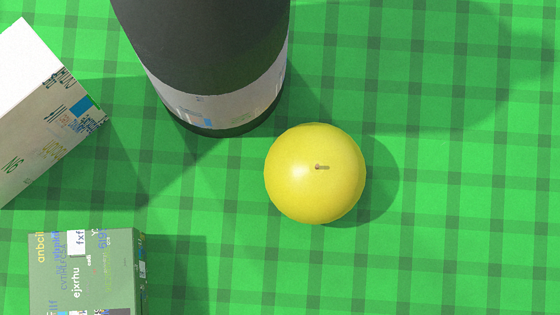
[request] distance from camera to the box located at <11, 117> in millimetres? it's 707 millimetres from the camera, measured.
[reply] 707 millimetres
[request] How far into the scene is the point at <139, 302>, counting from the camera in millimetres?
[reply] 817 millimetres
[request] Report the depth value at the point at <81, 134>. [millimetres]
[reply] 874 millimetres
